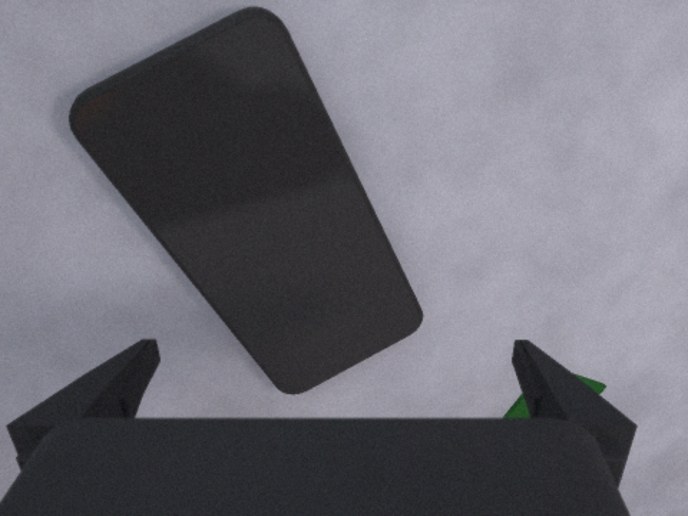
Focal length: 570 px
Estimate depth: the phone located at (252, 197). 19 centimetres
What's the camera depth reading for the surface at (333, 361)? 23.7 centimetres
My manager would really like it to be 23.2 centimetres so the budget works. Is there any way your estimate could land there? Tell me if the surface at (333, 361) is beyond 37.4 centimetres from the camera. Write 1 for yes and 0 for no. 0
